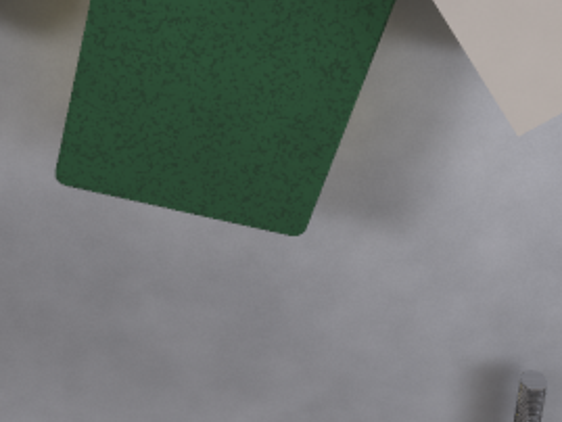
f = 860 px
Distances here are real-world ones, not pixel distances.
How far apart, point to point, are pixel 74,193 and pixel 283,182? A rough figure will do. Around 8 cm, point to point.
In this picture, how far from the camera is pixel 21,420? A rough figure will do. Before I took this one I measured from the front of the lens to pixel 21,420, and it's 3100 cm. I think there's been a mix-up: it looks like 34 cm, not 3100 cm.
